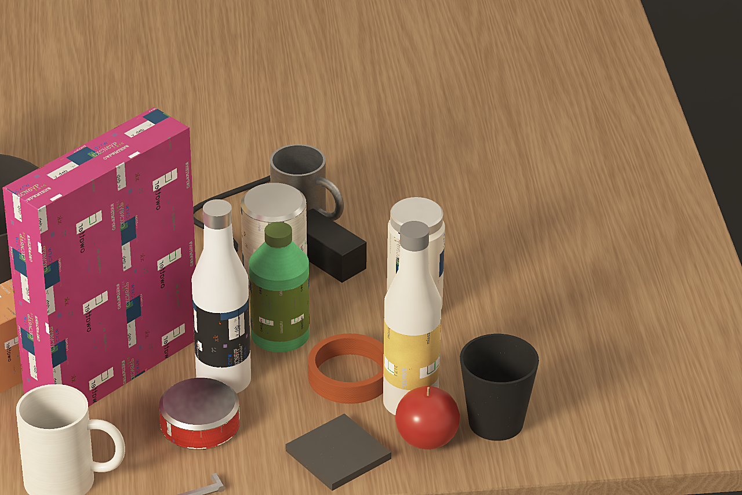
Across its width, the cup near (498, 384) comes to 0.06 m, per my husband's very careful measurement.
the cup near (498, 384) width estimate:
0.06 m
